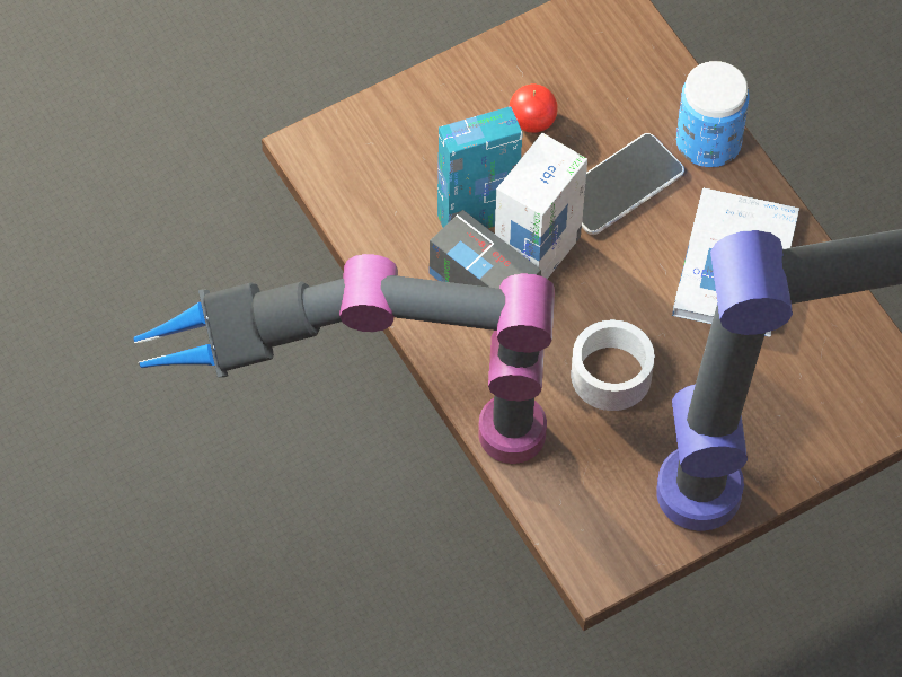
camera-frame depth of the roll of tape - 3.94 metres
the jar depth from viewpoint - 3.99 metres
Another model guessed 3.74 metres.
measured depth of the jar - 3.99 metres
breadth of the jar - 0.08 metres
